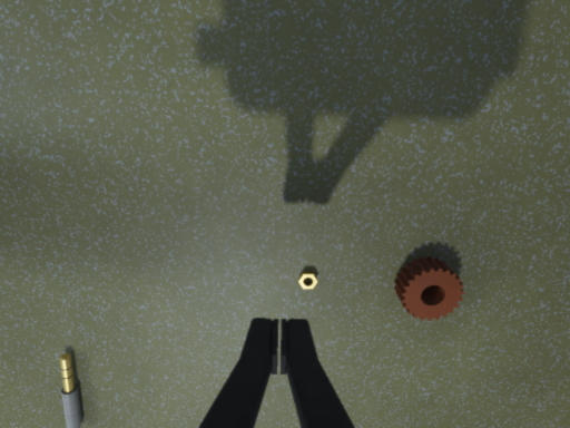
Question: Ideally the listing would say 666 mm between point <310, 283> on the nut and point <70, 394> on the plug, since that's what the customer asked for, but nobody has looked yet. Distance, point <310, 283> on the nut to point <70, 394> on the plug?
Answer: 187 mm

